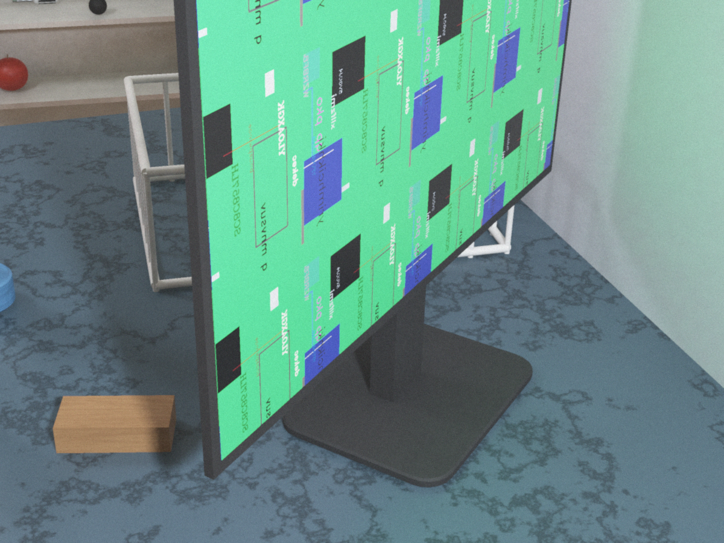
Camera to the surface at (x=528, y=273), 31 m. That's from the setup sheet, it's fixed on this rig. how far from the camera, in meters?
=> About 1.245 m, going by the photo. Is 31 m a typo?
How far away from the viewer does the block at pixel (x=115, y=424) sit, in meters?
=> About 0.946 m.
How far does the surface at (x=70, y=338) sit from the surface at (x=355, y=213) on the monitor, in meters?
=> About 0.427 m.
